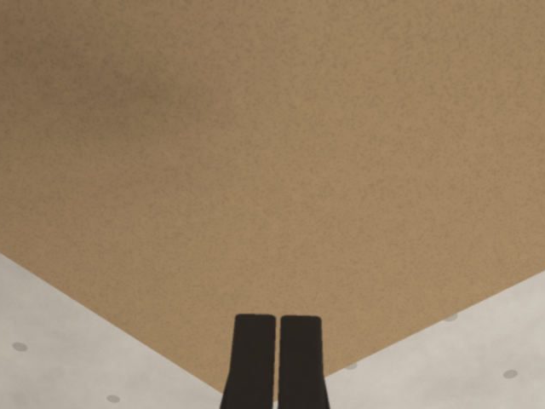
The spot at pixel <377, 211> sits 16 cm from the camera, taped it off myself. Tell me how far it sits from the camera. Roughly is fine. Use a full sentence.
The camera depth at the spot at pixel <377, 211> is 16 cm.
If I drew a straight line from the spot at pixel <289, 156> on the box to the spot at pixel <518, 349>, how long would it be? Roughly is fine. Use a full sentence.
As the crow flies, the spot at pixel <289, 156> on the box to the spot at pixel <518, 349> is 13 cm.
